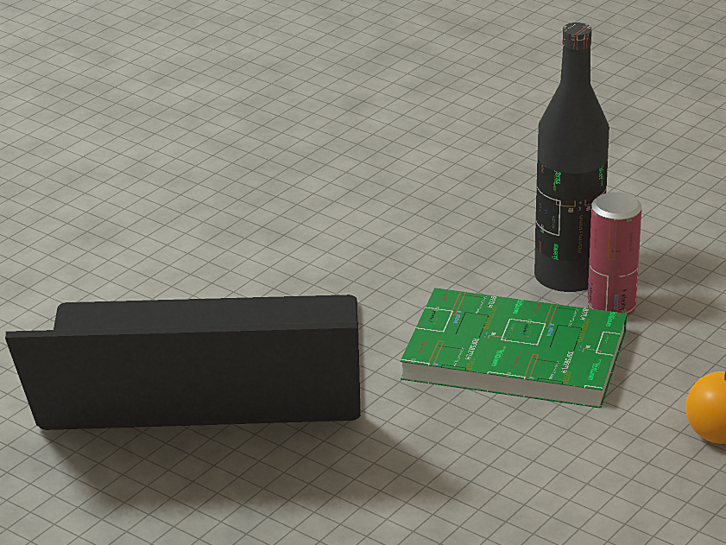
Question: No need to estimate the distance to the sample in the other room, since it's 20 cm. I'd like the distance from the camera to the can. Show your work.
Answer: Actual span ≈ 13.0 cm
Opposite edges: (610, 311), (617, 192)
Span in the image = sqrt((617 - 610)^2 + (311 - 192)^2) = 119 px
Focal length ≈ 2160 px
Distance = focal length * actual span / span in the image = 2160 * 13.0 / 119 = 236.0 cm
